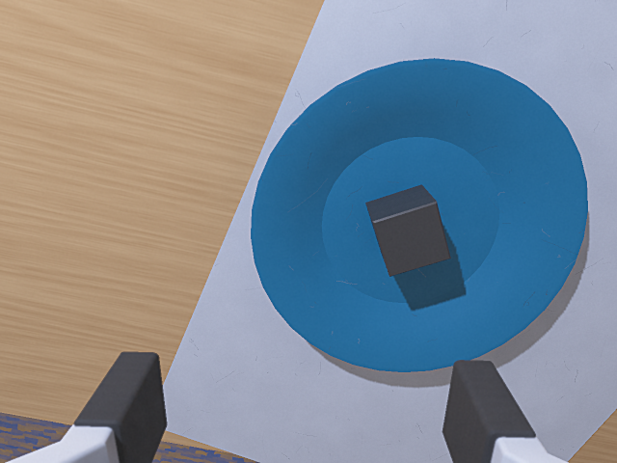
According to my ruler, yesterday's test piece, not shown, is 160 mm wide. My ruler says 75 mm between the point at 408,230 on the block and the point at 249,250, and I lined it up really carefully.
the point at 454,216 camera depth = 191 mm
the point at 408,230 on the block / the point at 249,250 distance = 75 mm
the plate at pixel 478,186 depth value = 186 mm
